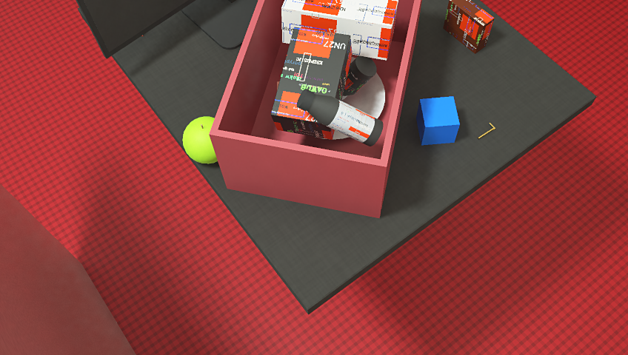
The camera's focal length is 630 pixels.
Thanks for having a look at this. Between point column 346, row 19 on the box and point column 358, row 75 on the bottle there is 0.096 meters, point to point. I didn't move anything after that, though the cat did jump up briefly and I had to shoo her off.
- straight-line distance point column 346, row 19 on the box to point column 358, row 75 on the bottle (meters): 0.096
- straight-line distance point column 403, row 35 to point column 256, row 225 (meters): 0.458
